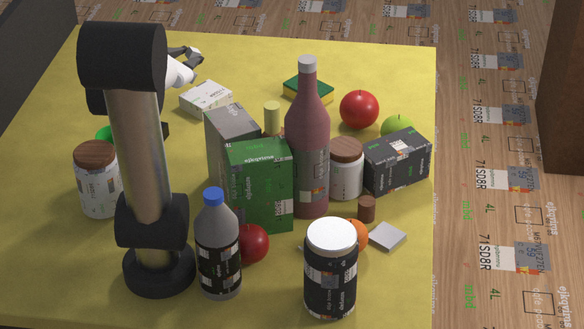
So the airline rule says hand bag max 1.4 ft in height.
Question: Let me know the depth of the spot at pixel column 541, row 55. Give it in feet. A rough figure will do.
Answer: About 10 ft

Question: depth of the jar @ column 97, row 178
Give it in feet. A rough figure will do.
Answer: About 5 ft

